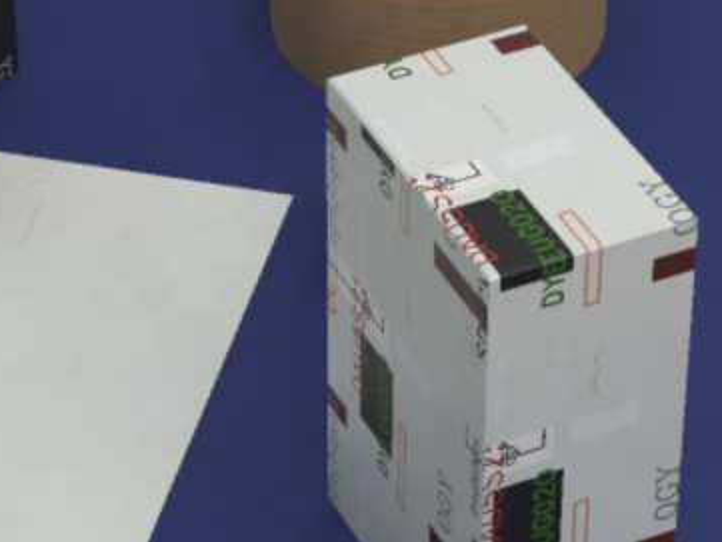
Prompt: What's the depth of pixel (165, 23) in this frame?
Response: 125.7 cm

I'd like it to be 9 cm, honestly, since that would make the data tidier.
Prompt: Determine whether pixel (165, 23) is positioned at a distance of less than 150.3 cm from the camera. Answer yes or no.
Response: yes

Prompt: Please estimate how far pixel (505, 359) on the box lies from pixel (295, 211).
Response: 25.6 cm

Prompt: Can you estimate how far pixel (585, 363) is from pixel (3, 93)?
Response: 34.1 cm

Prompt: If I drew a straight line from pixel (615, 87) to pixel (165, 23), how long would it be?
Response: 15.4 cm

